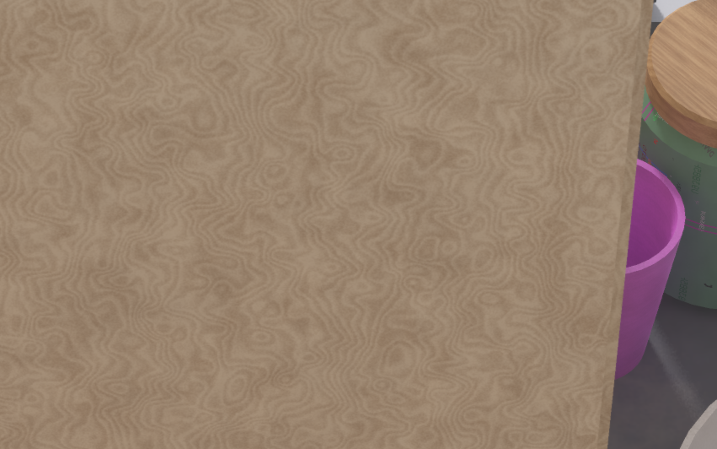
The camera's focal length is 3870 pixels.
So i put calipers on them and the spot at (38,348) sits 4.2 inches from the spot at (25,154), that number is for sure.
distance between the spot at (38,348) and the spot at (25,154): 4.2 inches.
